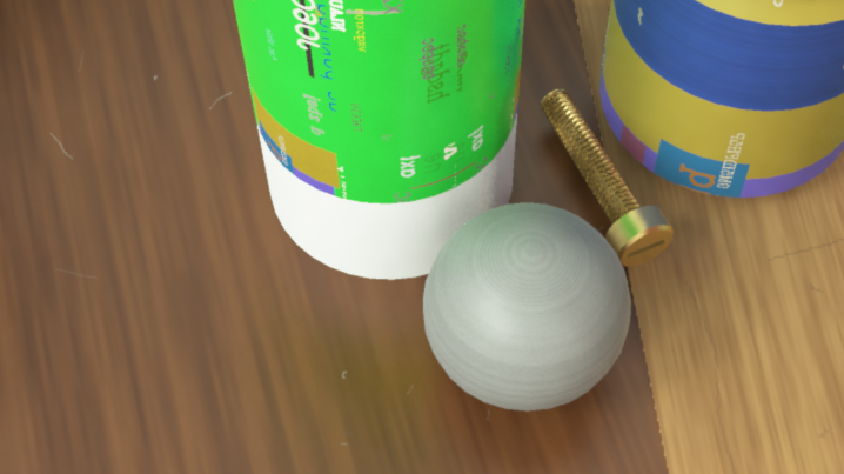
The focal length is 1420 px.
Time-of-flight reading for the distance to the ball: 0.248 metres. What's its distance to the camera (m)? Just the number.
0.248
